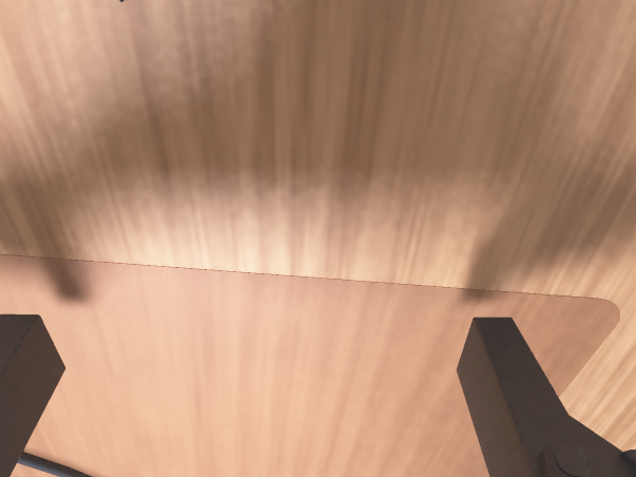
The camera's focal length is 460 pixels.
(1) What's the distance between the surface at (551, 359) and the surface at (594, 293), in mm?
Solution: ~29 mm
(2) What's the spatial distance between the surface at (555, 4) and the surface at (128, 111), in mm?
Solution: I get 81 mm.
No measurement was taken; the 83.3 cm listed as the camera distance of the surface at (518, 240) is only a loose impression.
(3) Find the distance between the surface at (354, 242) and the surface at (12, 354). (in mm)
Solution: 79 mm
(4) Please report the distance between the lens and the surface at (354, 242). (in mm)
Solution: About 113 mm from the camera.
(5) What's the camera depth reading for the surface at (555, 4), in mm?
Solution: It's 81 mm away.
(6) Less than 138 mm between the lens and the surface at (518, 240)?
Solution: yes
